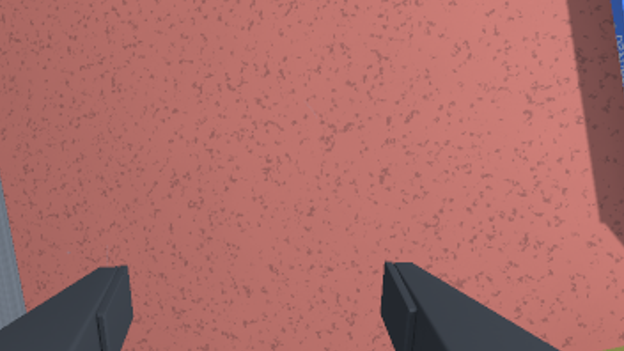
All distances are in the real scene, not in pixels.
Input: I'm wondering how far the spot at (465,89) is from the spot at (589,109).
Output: 3.9 centimeters
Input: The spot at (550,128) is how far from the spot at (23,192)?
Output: 21 centimeters
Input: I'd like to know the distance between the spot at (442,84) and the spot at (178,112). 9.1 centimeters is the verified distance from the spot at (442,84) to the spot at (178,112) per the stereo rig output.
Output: 9.1 centimeters
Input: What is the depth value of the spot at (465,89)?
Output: 17.6 centimeters
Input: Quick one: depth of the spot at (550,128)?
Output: 17.2 centimeters
